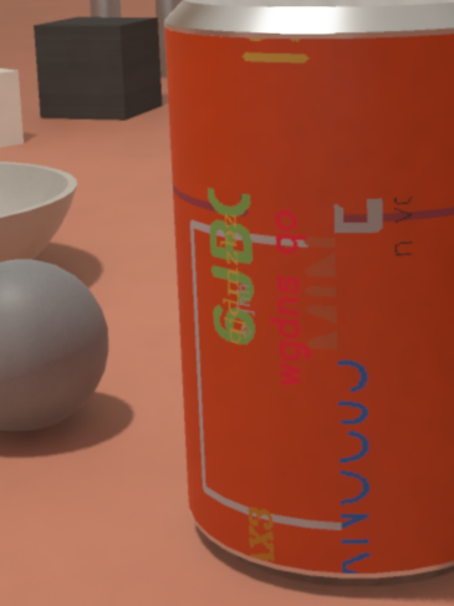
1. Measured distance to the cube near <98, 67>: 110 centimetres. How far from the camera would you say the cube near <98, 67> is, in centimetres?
110 centimetres
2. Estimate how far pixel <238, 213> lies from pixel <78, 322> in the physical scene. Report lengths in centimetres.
Around 12.9 centimetres
